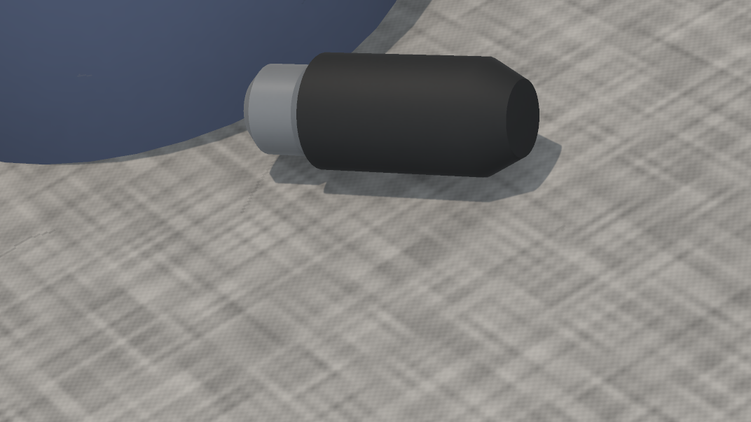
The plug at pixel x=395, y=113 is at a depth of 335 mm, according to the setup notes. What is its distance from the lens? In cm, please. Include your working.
Depth ≈ 33.5 cm (from the question)
No estimate is needed, so the answer is 33.5 cm.
